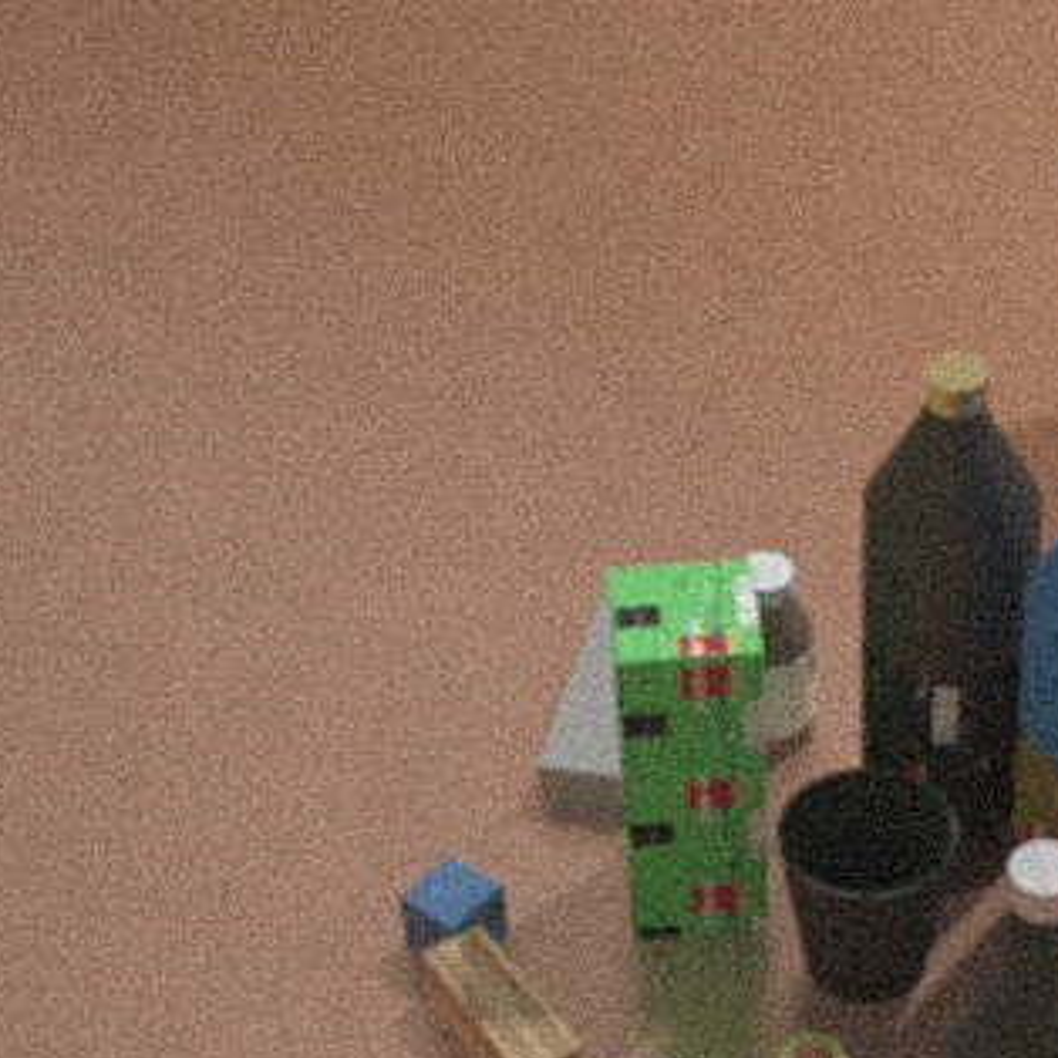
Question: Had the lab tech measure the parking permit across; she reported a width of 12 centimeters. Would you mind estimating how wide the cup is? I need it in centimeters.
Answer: 8 centimeters

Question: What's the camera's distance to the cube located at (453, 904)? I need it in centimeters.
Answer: 167 centimeters

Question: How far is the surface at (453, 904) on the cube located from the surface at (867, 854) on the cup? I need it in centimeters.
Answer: 21 centimeters

